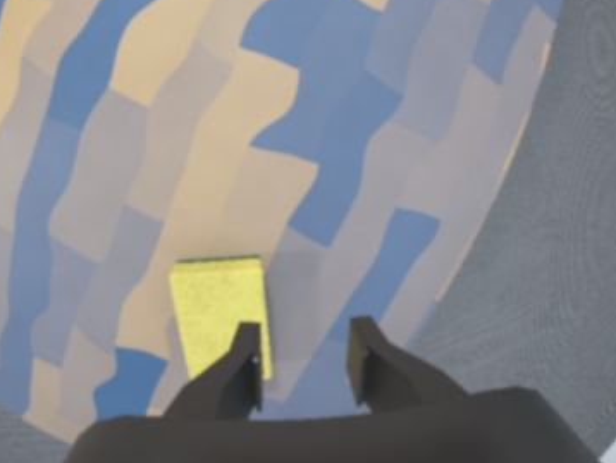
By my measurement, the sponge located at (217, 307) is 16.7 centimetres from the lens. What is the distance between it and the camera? 16.7 centimetres.
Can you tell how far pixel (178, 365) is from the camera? 19.7 centimetres.
